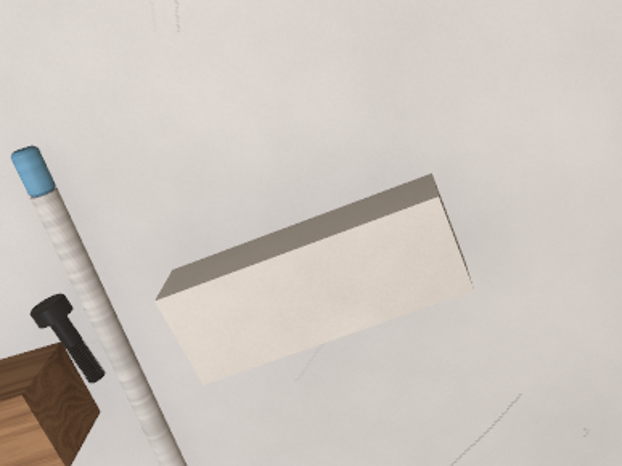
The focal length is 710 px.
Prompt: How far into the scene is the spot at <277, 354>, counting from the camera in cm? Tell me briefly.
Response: The spot at <277, 354> sits 21.6 cm from the camera.

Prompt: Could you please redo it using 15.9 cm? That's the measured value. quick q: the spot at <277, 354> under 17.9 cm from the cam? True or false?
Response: true

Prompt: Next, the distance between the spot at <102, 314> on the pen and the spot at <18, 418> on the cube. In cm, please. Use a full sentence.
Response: A straight line from the spot at <102, 314> on the pen to the spot at <18, 418> on the cube would be 2.7 cm long.

